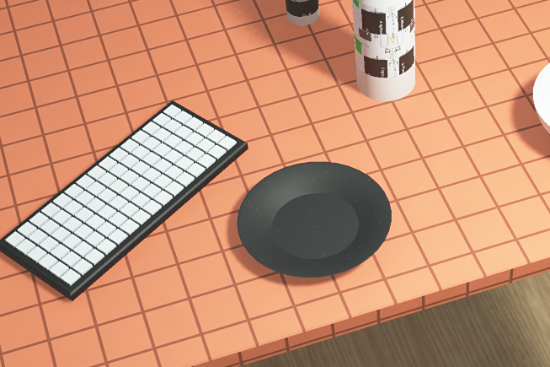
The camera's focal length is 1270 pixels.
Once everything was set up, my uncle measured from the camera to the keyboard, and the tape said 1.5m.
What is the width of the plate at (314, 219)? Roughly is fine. ~0.2m.
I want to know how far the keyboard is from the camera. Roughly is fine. 1.5m.
